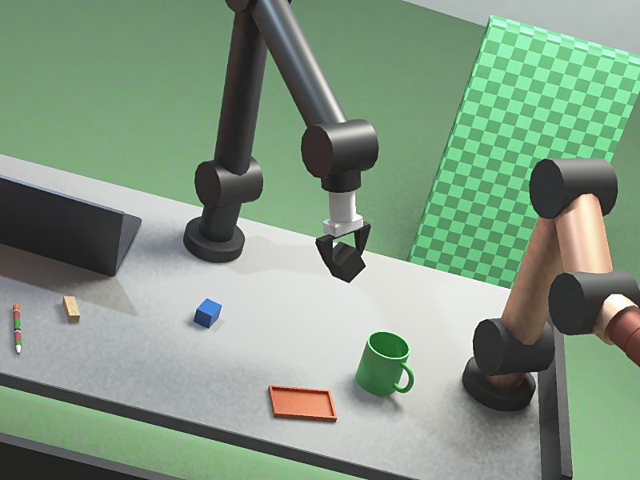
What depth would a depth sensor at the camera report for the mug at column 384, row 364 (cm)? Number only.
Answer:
284
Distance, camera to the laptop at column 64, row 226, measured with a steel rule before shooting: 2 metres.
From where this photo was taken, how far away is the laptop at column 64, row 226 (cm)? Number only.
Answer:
200
